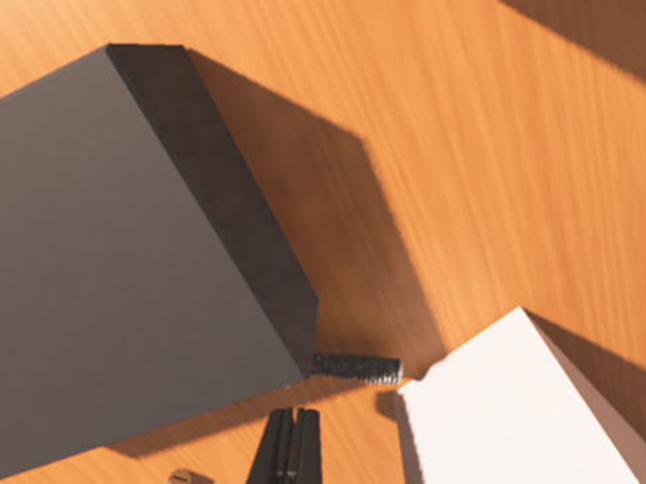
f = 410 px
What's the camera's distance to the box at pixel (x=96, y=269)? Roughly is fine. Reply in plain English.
The distance from the camera to the box at pixel (x=96, y=269) is 0.08 metres.
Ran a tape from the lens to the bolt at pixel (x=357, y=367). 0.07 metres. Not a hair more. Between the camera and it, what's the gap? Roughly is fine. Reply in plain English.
The depth of the bolt at pixel (x=357, y=367) is 0.07 metres.
